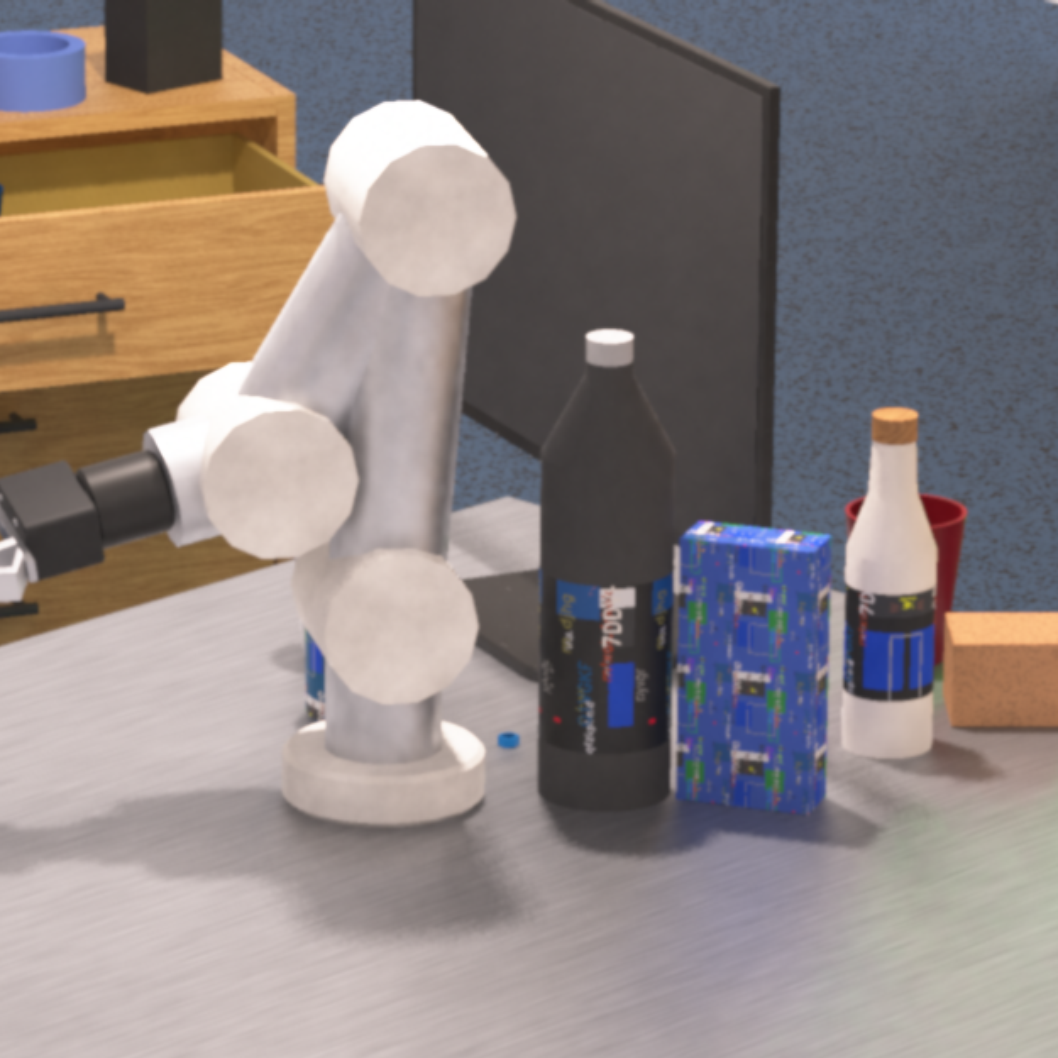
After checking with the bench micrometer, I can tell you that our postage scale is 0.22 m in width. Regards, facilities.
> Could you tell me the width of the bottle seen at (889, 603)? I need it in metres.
Roughly 0.06 m.
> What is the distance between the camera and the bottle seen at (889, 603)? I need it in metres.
Roughly 4.9 m.
